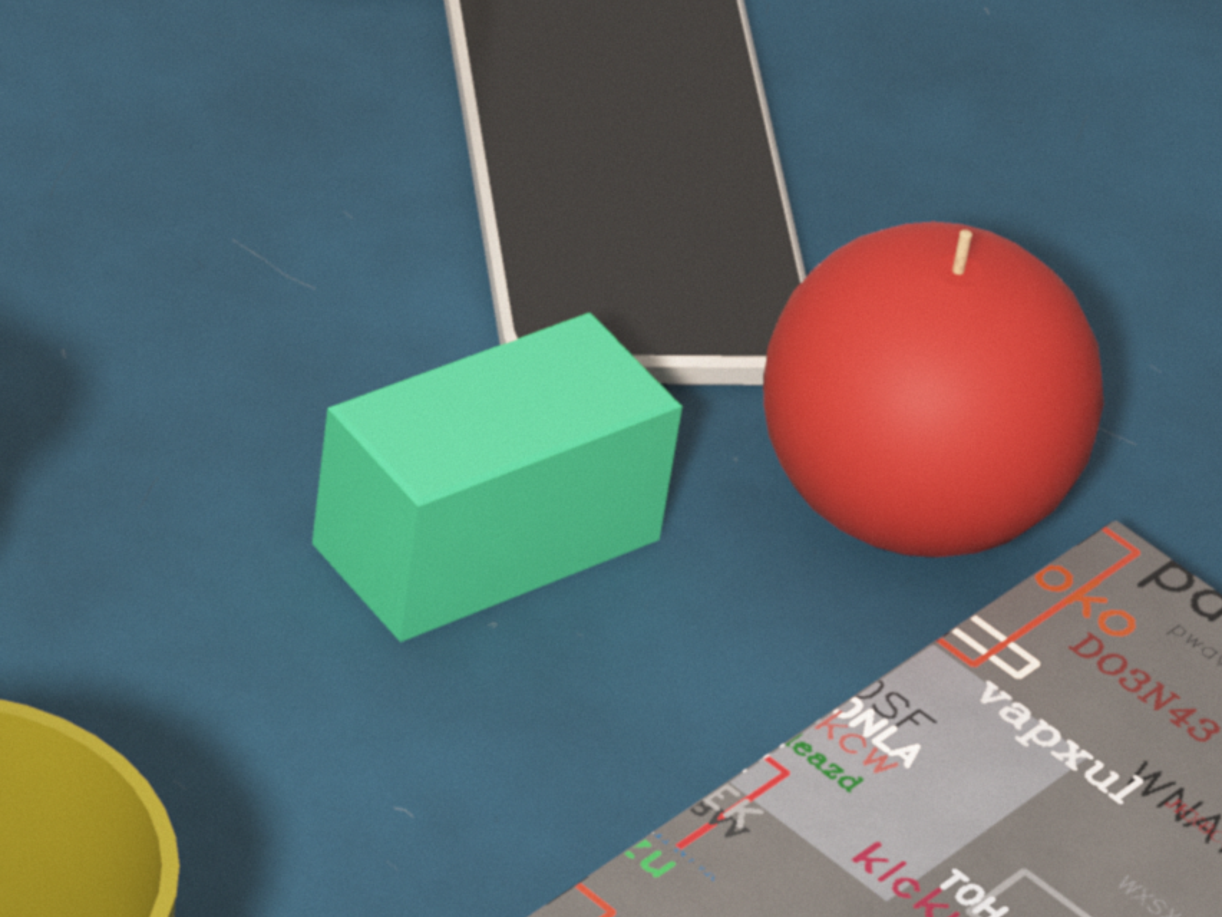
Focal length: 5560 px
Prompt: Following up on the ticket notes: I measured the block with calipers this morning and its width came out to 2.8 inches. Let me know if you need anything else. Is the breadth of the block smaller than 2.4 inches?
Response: No

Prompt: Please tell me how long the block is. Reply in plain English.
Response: The longest visible dimension of the block is 4.5 inches.

